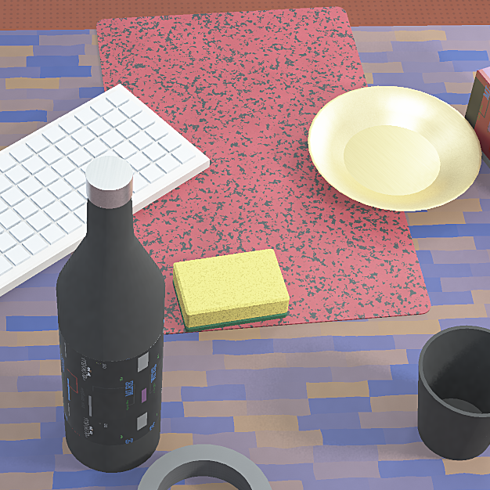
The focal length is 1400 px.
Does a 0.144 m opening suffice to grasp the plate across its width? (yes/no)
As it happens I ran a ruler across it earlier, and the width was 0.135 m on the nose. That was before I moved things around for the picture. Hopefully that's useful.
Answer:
yes
